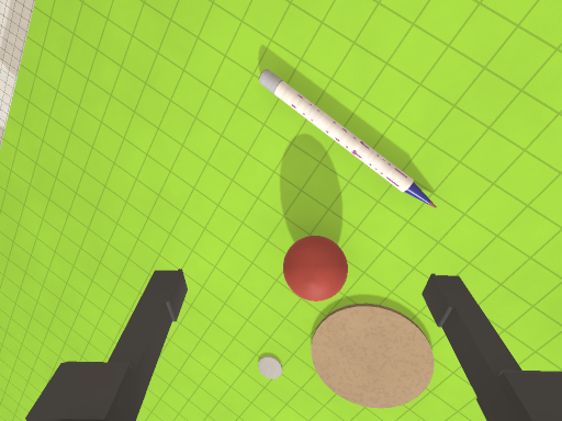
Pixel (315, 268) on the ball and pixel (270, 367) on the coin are 13 centimetres apart.
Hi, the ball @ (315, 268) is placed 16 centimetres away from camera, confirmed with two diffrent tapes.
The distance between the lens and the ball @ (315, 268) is 16 centimetres.
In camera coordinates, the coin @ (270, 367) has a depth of 23 centimetres.
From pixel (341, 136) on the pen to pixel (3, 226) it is 33 centimetres.
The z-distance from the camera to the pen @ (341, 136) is 17 centimetres.
